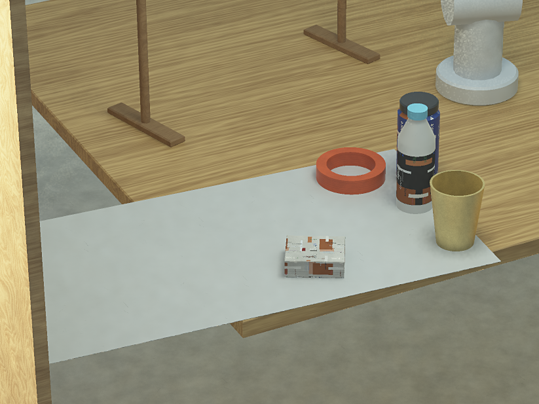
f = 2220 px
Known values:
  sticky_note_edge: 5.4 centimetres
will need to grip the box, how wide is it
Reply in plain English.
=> It's about 9 centimetres across.
